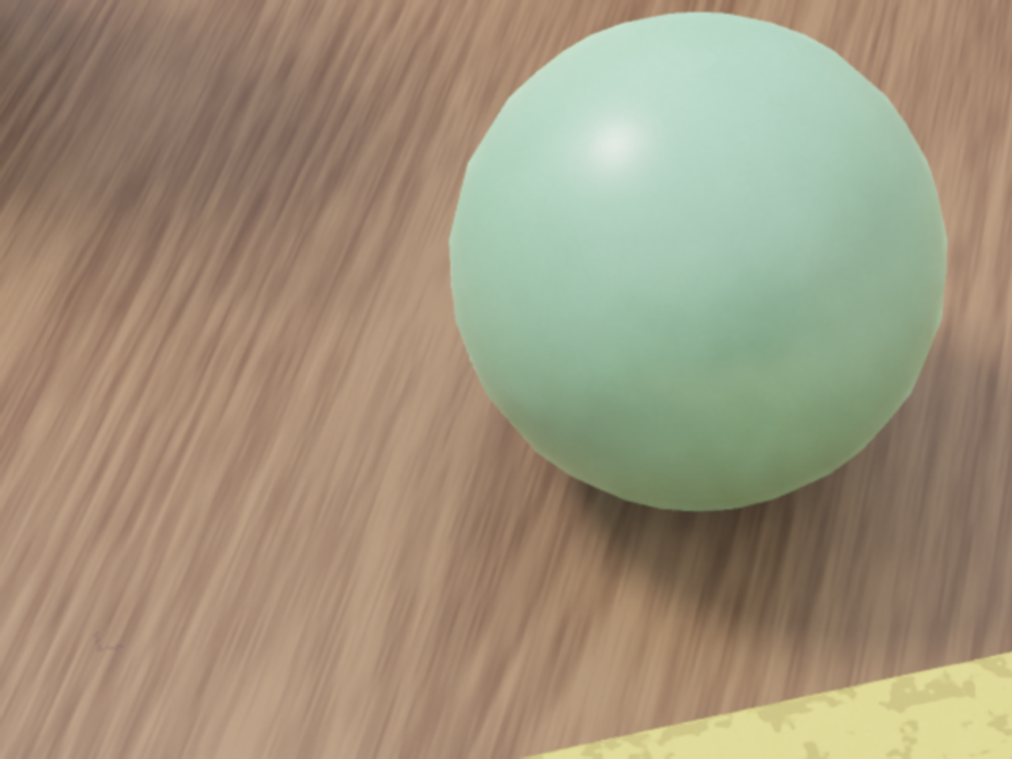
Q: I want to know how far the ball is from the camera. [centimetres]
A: 36.5 centimeters
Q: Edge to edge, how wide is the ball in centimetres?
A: 6.5 centimeters
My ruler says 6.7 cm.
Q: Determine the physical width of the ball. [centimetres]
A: 6.7 centimeters
